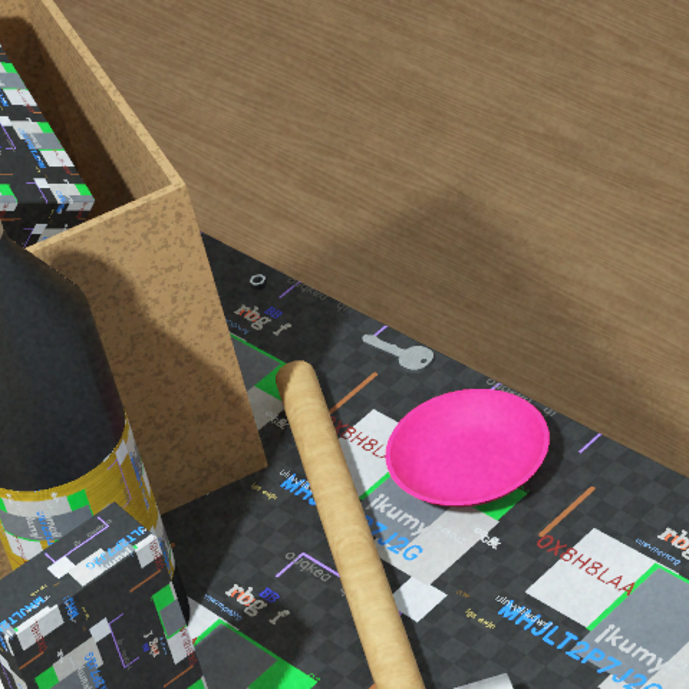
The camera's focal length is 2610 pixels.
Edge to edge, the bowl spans 0.09 m.
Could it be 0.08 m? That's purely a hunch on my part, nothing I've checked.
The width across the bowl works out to 0.09 m.
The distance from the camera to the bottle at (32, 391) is 1.33 m.
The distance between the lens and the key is 1.61 m.
